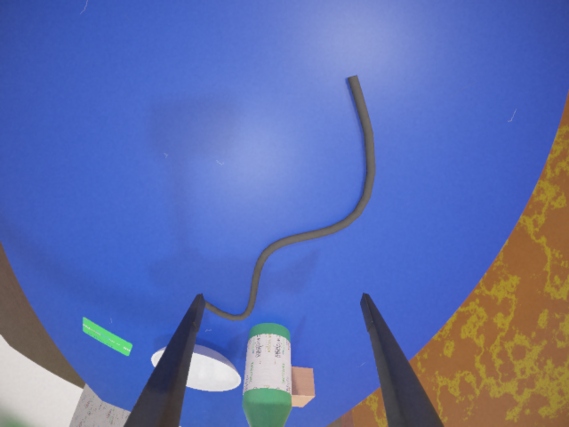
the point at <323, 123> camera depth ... 16 cm
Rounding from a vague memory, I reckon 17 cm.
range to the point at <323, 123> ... 16 cm
